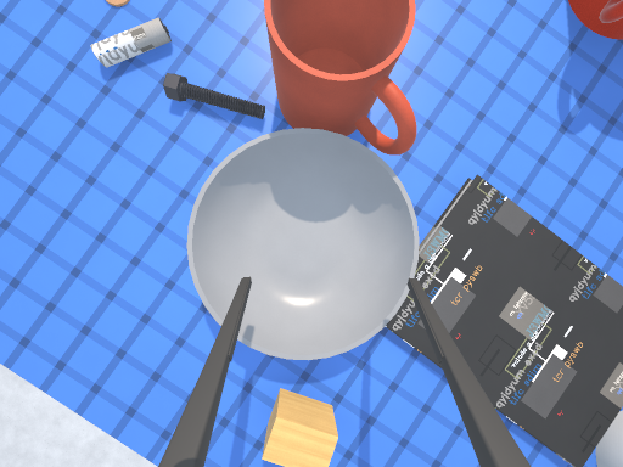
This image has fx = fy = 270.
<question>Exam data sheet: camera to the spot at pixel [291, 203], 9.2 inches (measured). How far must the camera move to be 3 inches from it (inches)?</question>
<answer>6.2 inches</answer>
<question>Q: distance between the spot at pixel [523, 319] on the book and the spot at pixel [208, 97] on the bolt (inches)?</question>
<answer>about 12.7 inches</answer>
